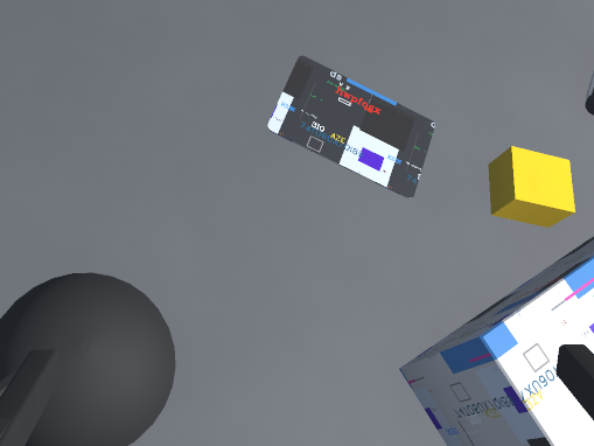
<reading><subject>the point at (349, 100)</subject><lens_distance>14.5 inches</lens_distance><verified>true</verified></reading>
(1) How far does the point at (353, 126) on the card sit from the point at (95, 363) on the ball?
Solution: 7.9 inches.
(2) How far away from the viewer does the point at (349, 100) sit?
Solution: 14.5 inches.
